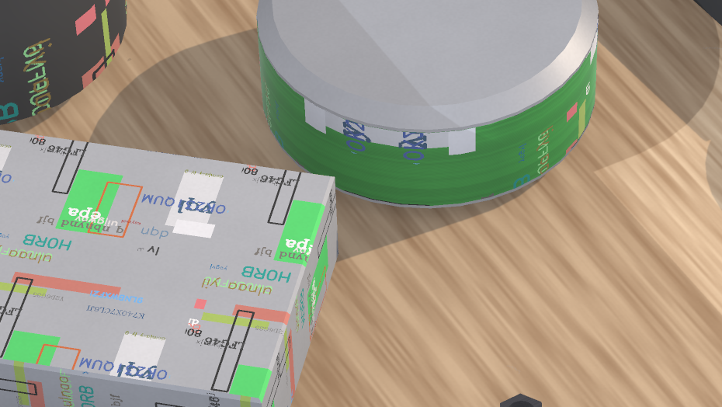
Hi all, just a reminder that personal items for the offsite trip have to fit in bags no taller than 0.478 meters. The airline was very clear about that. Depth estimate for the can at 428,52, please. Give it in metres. 0.78 meters.
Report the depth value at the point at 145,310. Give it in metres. 0.732 meters.
